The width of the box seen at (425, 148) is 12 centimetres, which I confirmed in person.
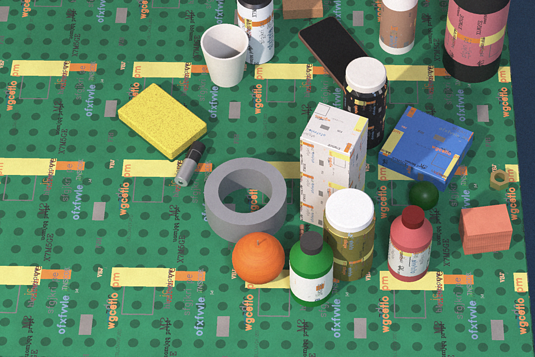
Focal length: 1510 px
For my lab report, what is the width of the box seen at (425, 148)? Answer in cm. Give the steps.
Actual size = 12.0 cm (given)
So the width is 12.0 cm.
